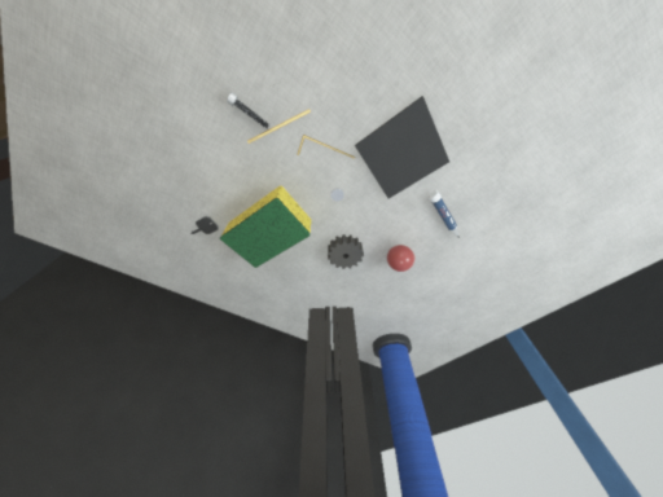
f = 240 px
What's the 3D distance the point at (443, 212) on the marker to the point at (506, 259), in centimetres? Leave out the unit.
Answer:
17.7
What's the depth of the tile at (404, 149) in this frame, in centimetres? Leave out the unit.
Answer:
29.4
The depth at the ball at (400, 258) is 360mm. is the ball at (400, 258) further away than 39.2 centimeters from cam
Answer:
no
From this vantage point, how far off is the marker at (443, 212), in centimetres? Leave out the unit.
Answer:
34
